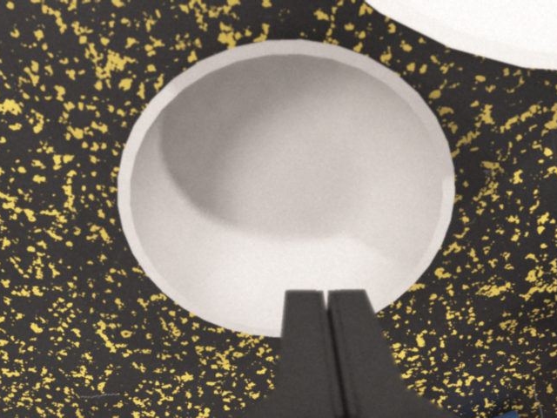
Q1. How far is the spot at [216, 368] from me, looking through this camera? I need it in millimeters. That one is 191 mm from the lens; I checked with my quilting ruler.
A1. 191

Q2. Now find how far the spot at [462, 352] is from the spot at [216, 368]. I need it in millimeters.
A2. 94

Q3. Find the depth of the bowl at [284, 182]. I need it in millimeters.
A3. 148

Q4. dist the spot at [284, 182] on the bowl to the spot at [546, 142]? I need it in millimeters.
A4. 79

